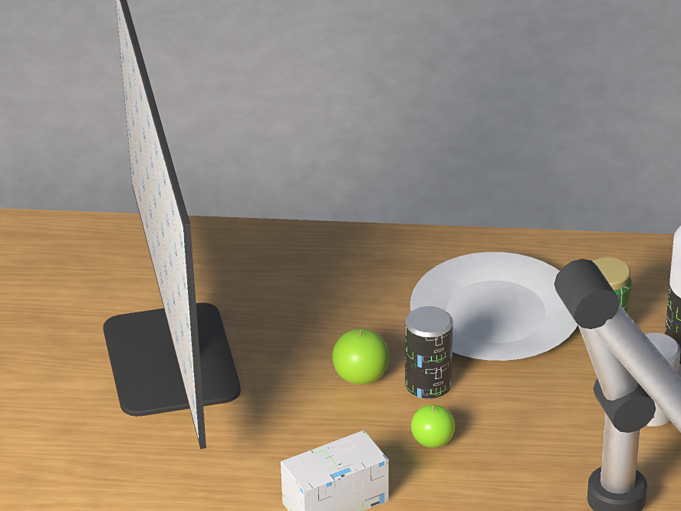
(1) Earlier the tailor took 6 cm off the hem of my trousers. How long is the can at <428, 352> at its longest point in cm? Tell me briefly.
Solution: The longest visible dimension of the can at <428, 352> is 13 cm.
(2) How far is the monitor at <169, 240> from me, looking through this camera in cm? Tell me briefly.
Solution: The distance from the camera to the monitor at <169, 240> is 312 cm.
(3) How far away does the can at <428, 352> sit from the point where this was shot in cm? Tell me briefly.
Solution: In camera coordinates, the can at <428, 352> has a depth of 330 cm.
